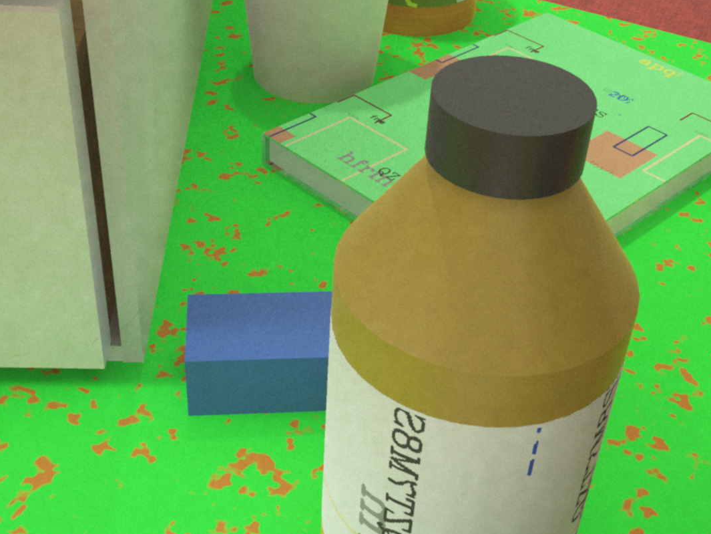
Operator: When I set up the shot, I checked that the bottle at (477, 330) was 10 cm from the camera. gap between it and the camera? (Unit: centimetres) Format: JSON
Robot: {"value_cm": 10}
